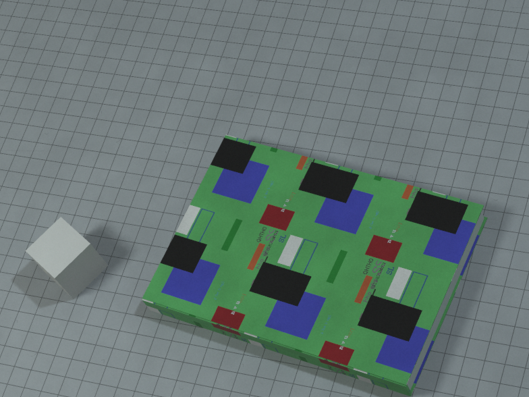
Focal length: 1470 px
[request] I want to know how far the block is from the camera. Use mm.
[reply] 1126 millimetres
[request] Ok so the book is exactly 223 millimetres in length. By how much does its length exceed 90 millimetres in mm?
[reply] 133 millimetres
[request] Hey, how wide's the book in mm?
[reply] 155 millimetres
